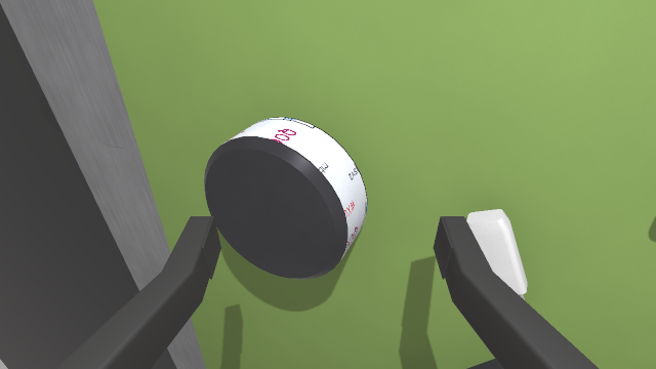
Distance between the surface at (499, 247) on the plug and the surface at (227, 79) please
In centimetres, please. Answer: ~16cm
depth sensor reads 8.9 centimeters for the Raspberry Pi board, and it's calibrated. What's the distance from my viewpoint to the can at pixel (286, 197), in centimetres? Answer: ~18.3cm
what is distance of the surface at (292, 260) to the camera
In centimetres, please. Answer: ~20.4cm
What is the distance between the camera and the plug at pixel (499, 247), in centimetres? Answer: ~17.4cm
